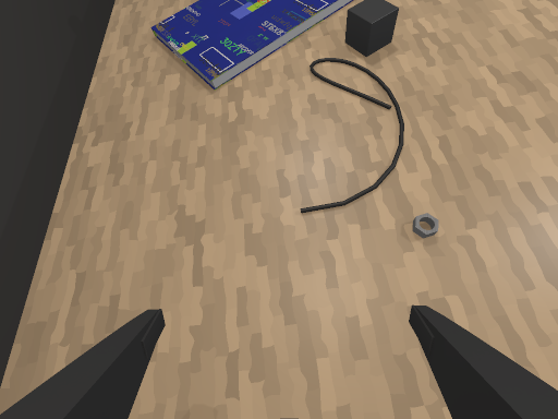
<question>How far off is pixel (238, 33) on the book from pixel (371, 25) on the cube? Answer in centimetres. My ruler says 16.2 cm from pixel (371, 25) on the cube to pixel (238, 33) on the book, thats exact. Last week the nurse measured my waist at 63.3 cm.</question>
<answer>16.2 cm</answer>
